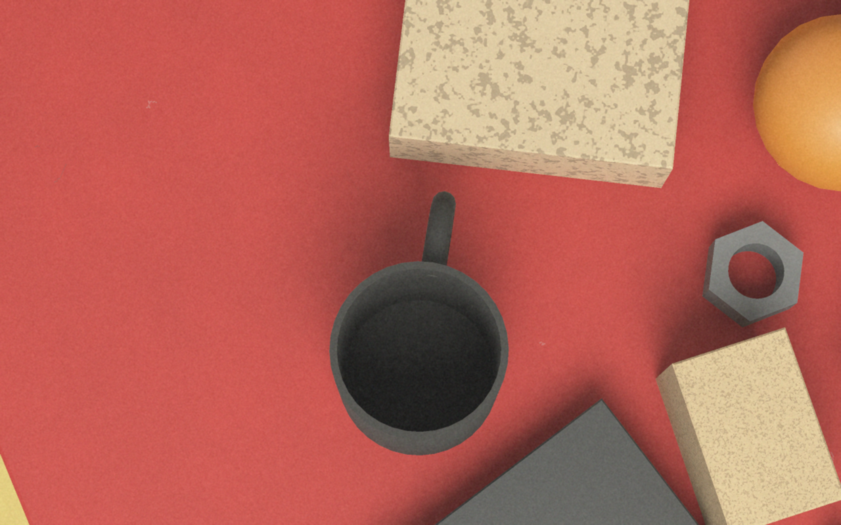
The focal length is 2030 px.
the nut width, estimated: 44 millimetres
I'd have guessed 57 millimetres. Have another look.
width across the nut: 44 millimetres
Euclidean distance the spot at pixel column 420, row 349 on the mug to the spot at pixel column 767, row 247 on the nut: 157 millimetres
